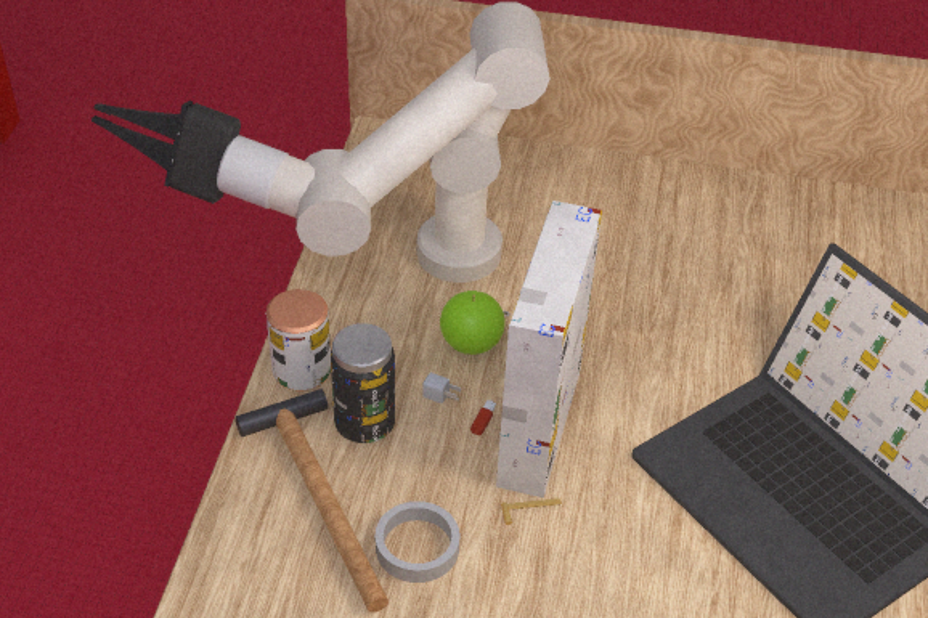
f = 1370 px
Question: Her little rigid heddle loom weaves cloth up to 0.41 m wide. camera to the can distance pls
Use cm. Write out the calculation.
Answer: Real size ≈ 6.9 cm
Endpoints: (269, 341), (327, 337)
Apparent size = √((327 - 269)² + (341 - 337)²) = 58 px
Distance from the camera = focal length × real size / apparent size = 1370 × 6.9 / 58 = 163.0 cm
